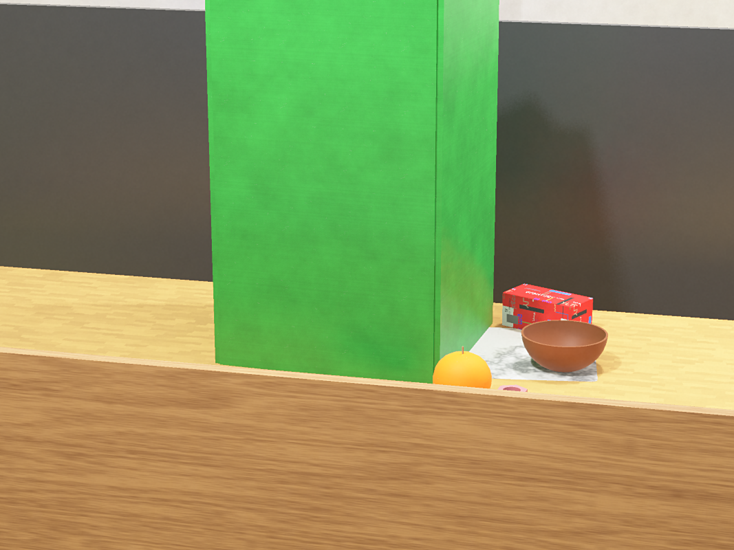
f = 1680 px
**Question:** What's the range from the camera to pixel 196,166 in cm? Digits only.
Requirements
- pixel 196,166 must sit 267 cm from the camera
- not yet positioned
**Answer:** 309

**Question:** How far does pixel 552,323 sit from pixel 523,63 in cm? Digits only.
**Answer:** 58

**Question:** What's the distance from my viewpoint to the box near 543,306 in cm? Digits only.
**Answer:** 258

